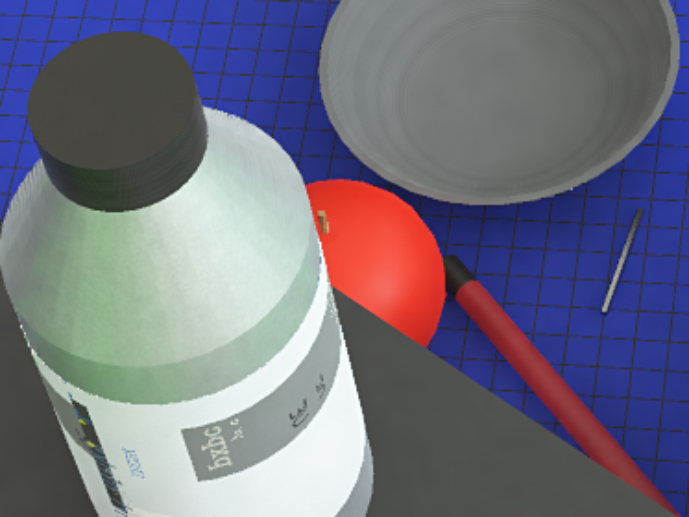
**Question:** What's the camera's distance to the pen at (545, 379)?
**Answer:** 103.4 cm.

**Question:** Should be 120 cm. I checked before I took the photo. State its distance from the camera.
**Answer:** 120 cm.

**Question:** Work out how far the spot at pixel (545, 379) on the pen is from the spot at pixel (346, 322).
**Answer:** 42.6 cm.

